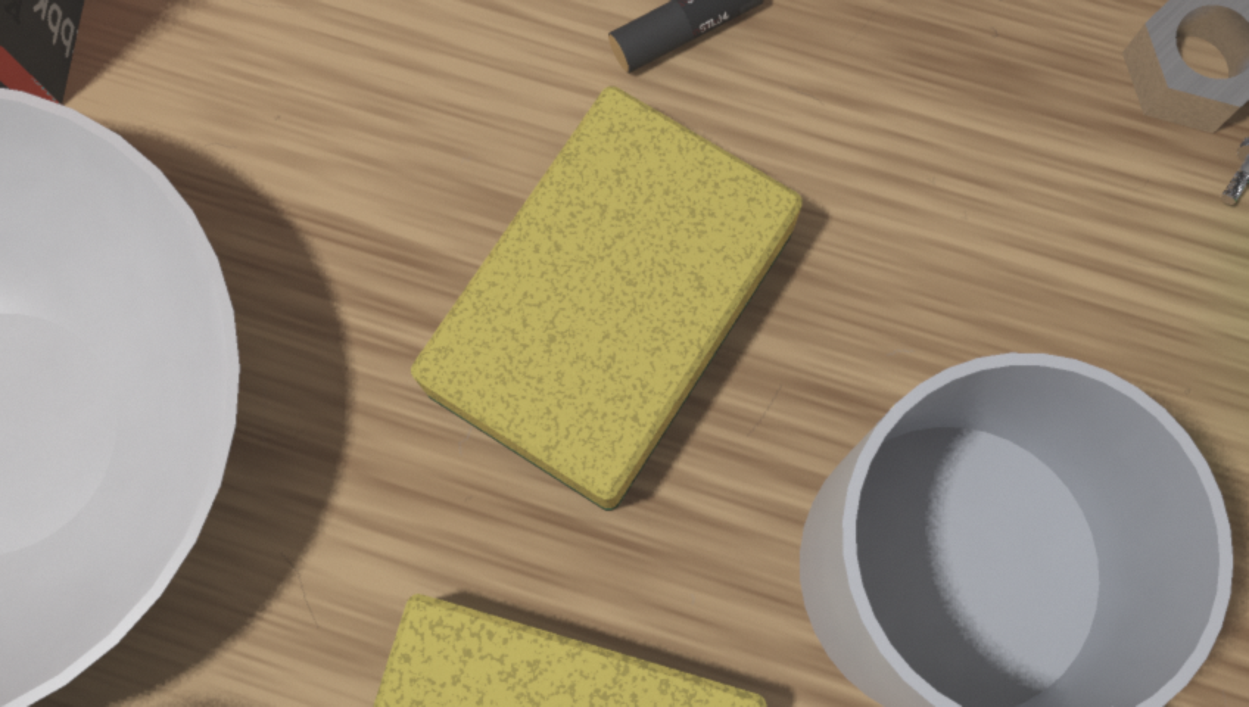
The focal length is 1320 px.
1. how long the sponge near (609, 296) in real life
approximately 0.107 metres
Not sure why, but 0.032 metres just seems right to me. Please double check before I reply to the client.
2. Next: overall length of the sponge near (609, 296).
approximately 0.107 metres
